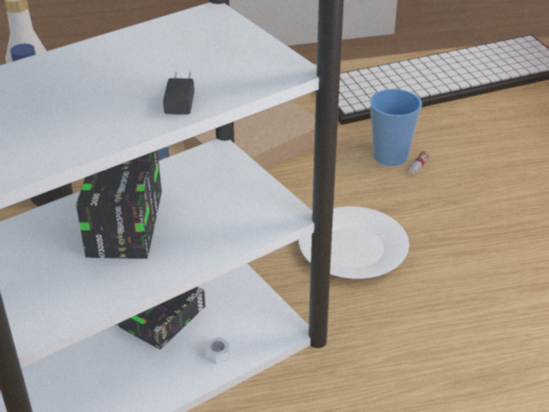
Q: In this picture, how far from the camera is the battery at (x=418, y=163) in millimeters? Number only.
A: 1295
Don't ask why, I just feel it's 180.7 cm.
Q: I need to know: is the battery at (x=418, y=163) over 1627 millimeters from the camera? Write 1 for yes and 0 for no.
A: 0
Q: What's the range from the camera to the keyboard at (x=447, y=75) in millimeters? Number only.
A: 1491
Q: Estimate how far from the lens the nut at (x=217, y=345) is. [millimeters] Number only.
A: 1014
